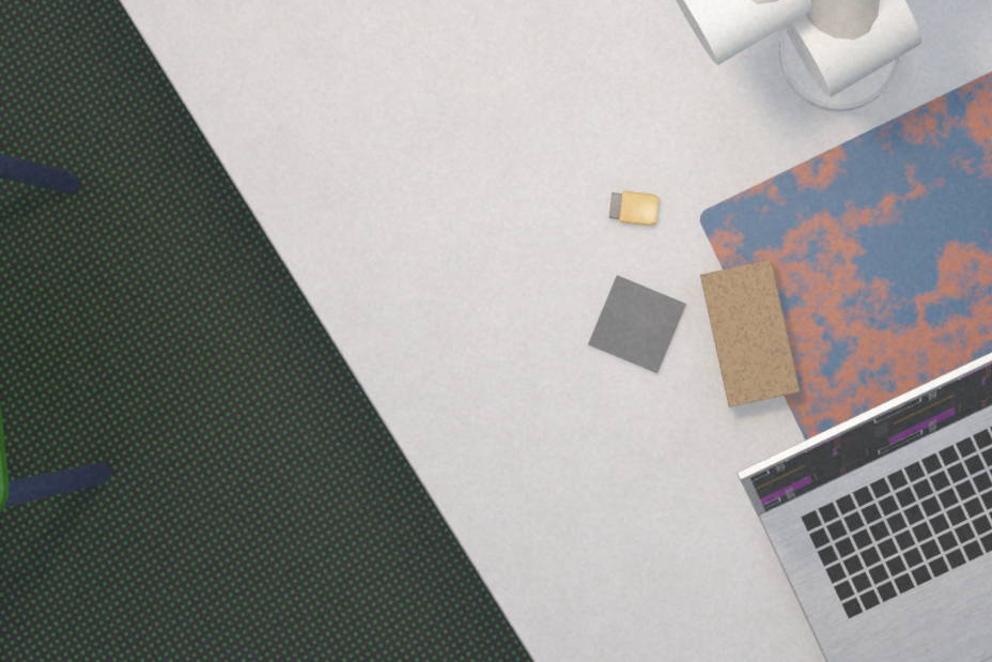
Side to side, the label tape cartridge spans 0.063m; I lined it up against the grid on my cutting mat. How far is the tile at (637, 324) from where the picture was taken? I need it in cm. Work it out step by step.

Real span ~ 7.6 cm
Edges: (602, 309), (672, 338)
Apparent span = sqrt((672 - 602)**2 + (338 - 309)**2) = 76 px
Focal length ~ 2150 px
Depth = focal length * real span / apparent span = 2150 * 7.6 / 76 = 215.0 cm
